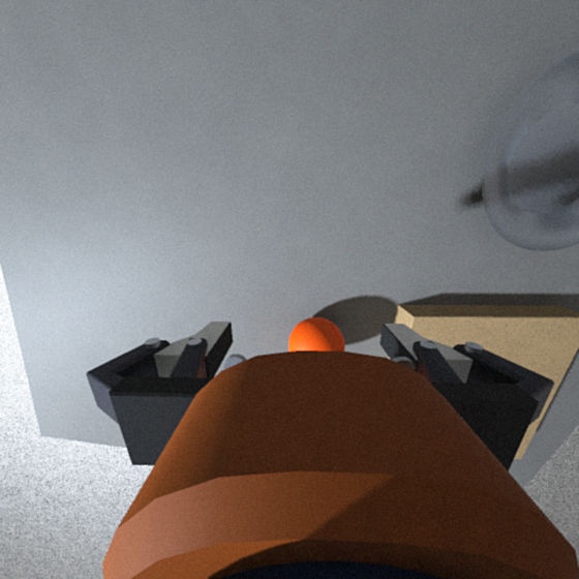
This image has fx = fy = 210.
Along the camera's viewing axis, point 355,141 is 179mm out.
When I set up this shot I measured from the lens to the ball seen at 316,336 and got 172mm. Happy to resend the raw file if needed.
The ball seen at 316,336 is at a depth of 172mm.
